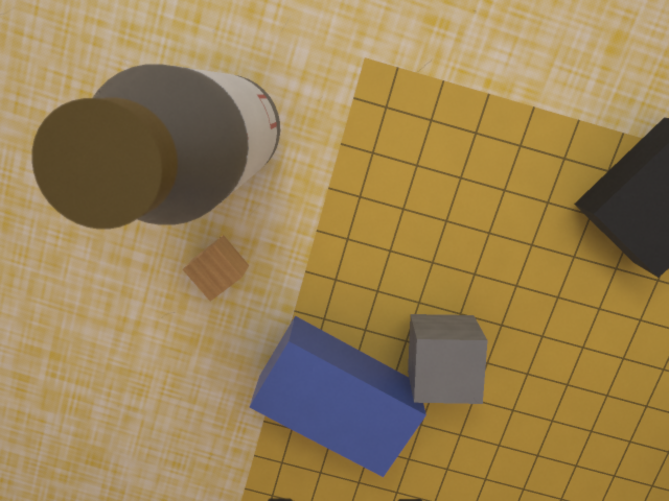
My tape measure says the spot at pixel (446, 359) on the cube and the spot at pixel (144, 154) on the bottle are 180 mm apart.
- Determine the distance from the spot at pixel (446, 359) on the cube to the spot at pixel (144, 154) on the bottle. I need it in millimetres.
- 180 mm.
